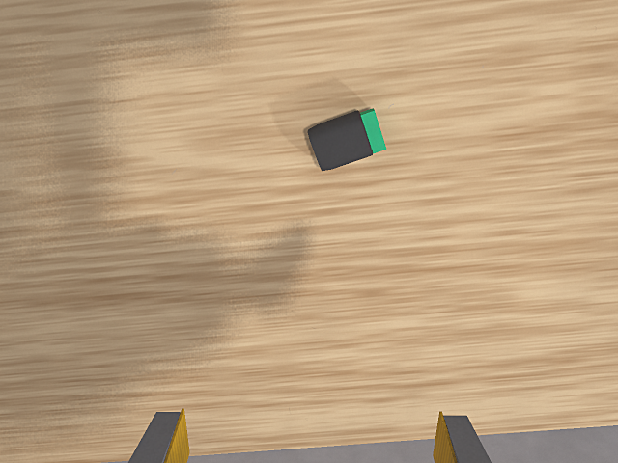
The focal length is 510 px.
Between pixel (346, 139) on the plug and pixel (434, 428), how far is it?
around 25 cm
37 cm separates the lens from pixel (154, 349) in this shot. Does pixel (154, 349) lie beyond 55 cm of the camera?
no
